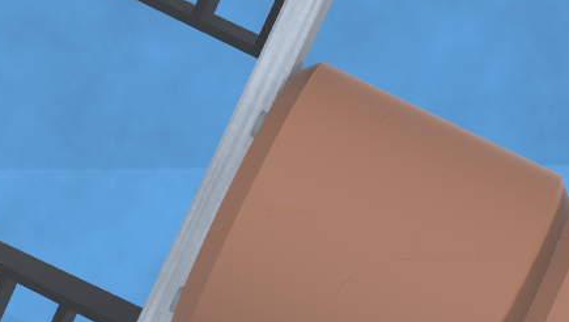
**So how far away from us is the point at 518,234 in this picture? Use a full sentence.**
The point at 518,234 is at a depth of 0.378 m.

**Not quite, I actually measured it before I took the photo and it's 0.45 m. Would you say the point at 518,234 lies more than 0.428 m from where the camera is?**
Yes

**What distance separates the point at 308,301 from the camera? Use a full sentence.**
The depth of the point at 308,301 is 0.447 m.

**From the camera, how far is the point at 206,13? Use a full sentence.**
Along the camera's viewing axis, the point at 206,13 is 0.475 m out.

